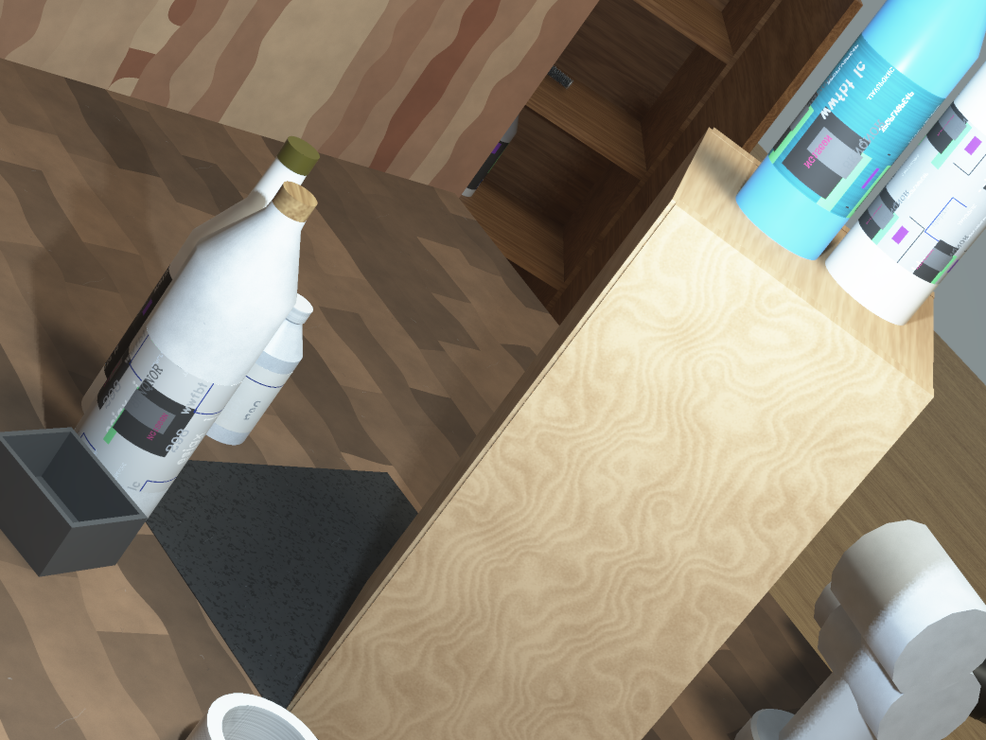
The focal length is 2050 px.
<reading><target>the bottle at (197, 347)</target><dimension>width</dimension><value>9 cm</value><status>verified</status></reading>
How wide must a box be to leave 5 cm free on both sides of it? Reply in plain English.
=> That comes to 19 cm.
